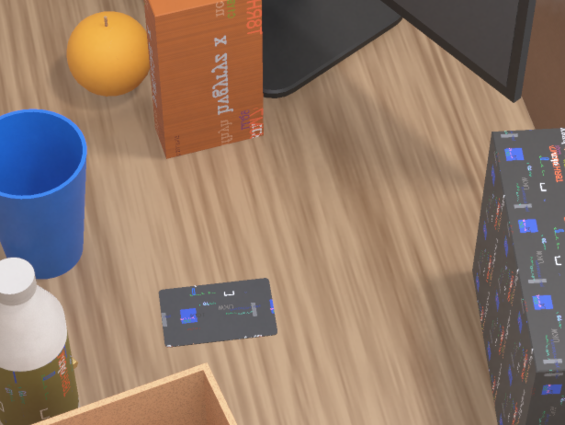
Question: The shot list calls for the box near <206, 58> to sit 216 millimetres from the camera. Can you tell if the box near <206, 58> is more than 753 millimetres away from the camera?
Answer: Yes

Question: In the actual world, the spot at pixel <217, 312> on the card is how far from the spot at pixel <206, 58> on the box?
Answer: Around 196 millimetres

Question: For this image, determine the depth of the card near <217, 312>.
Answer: Around 1350 millimetres

